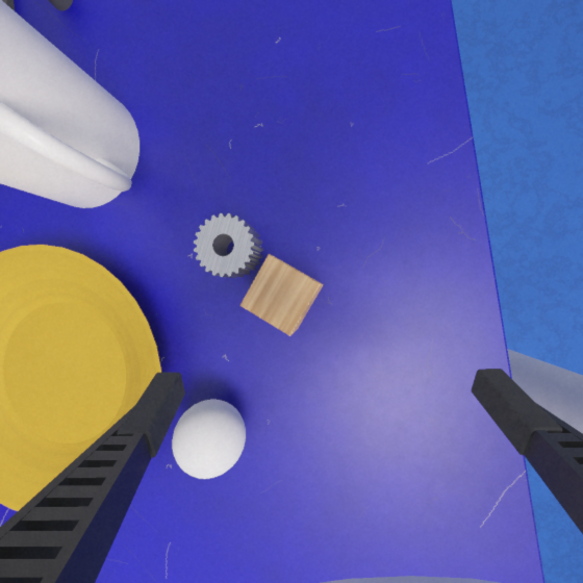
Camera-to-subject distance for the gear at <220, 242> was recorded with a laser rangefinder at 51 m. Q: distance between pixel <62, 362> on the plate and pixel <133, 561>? 0.153 m
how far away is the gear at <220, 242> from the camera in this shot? Roughly 0.182 m. The 51 m figure must have the wrong number or unit.
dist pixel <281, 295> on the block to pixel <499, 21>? 1.442 m
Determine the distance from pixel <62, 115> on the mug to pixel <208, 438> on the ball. 0.186 m
